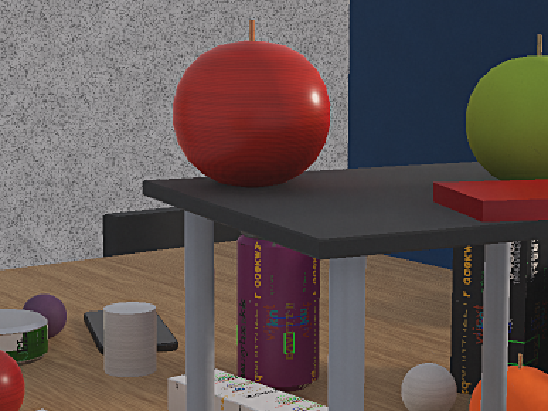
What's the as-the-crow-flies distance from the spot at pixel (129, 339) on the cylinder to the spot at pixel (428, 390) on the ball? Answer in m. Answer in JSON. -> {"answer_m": 0.275}
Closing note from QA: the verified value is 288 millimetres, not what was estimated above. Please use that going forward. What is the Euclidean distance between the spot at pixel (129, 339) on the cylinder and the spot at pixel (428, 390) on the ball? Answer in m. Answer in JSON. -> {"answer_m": 0.288}
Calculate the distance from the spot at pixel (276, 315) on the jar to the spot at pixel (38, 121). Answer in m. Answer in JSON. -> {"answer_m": 3.502}
